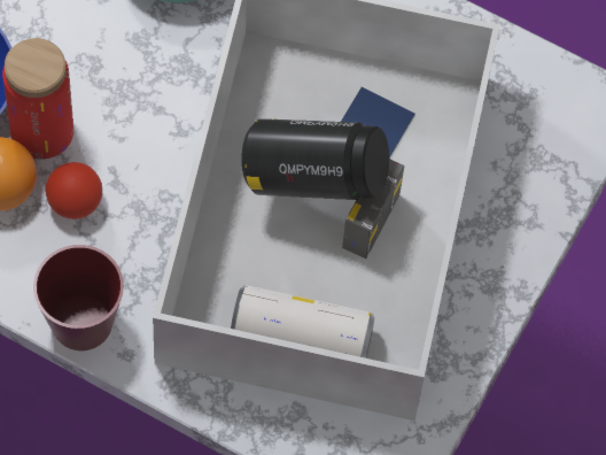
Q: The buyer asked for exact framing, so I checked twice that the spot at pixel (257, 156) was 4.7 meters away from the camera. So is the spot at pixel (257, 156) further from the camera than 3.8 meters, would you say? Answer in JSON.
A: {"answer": true}
